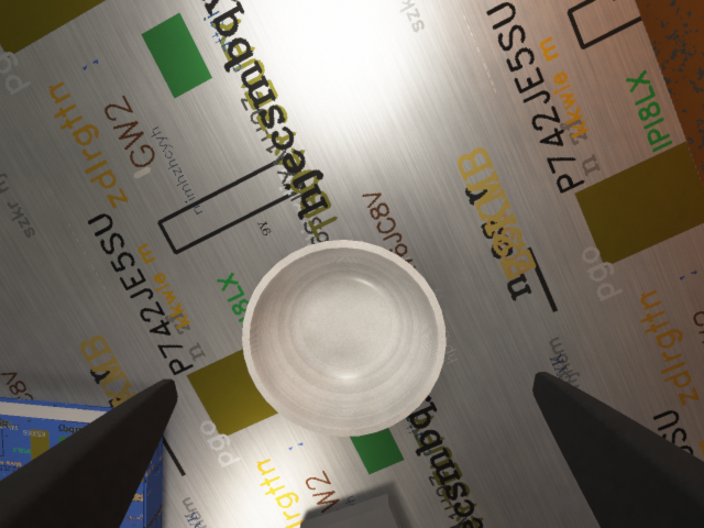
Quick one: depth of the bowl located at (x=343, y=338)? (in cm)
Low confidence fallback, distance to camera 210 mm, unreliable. Looks like 16.8cm.
